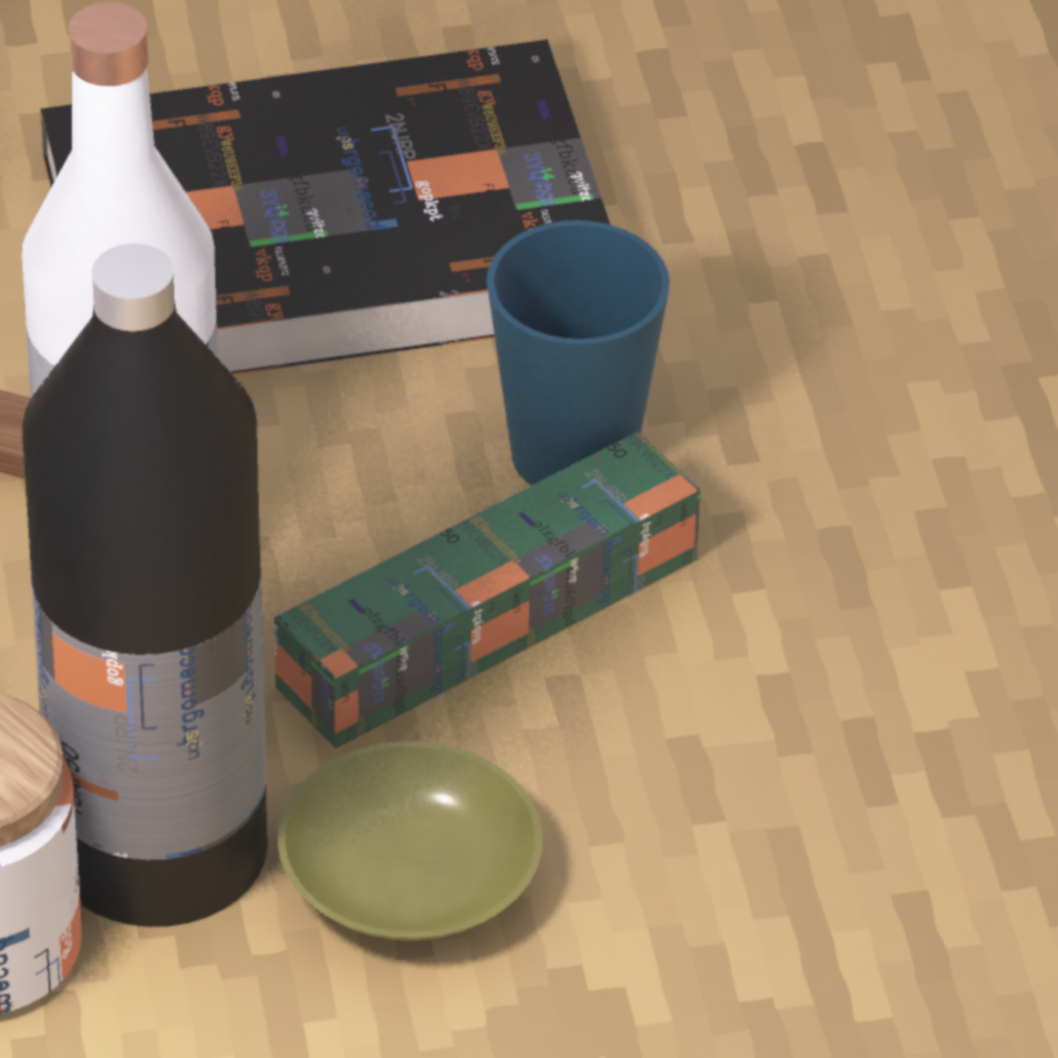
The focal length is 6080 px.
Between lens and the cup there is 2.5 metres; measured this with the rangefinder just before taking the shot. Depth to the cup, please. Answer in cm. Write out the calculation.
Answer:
Distance from the camera = 250.0 cm (as stated)
There's nothing to calculate: the depth is 250.0 cm.
